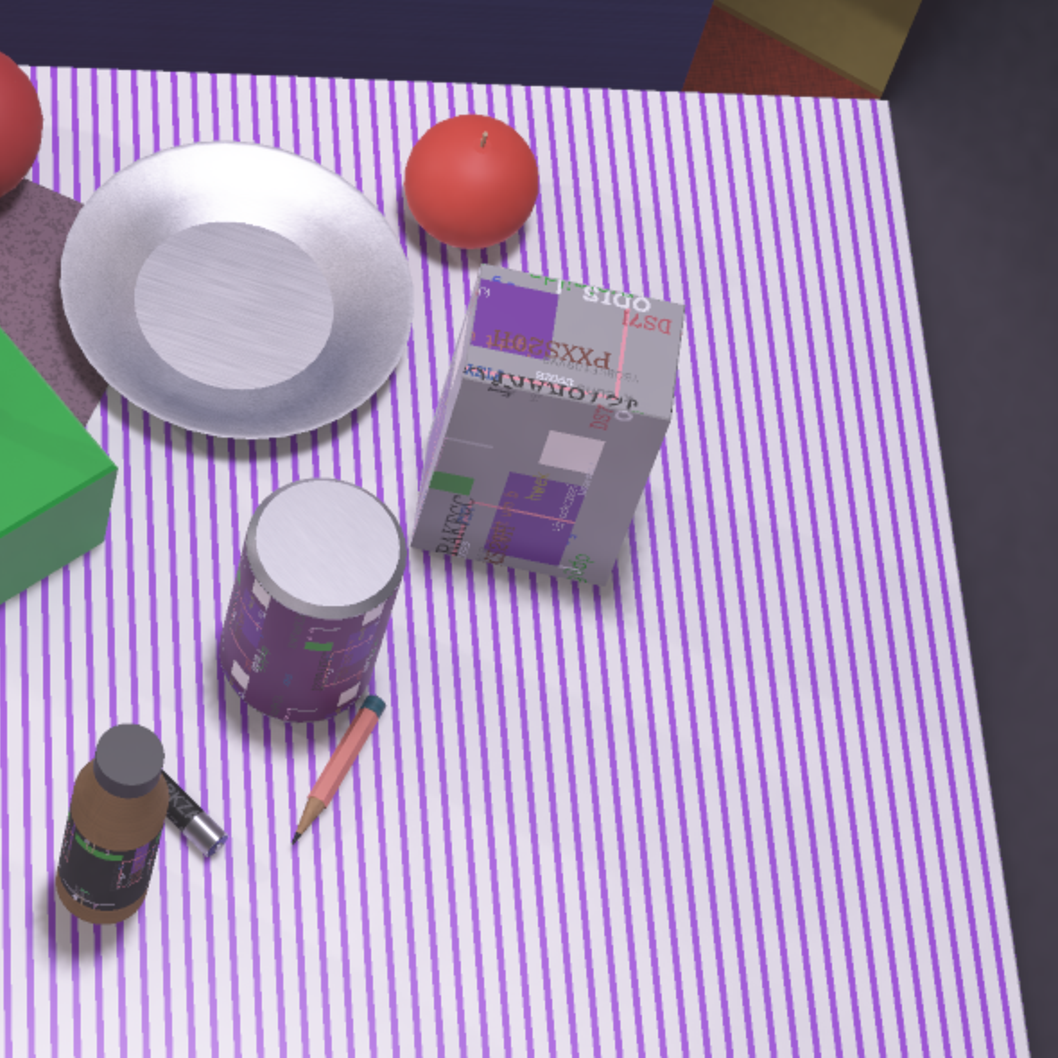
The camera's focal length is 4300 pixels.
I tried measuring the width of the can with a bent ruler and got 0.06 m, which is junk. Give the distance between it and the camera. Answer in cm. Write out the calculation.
True size ≈ 7.1 cm
Endpoints: (236, 581), (387, 619)
Size in the image = sqrt((387 - 236)^2 + (619 - 581)^2) = 156 px
Distance from the camera = focal length * true size / size in the image = 4300 * 7.1 / 156 = 195.7 cm
